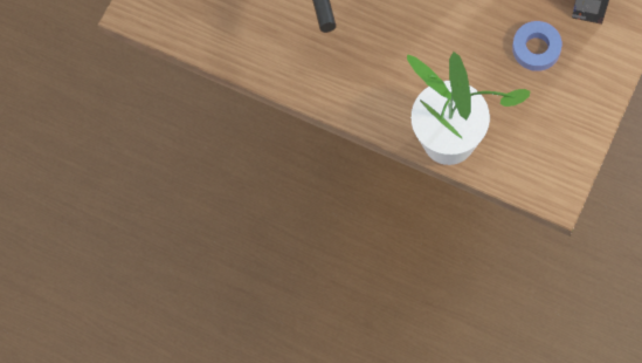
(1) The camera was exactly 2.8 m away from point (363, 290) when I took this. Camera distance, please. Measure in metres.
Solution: 2.8 m.
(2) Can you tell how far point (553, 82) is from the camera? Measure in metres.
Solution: 1.95 m.
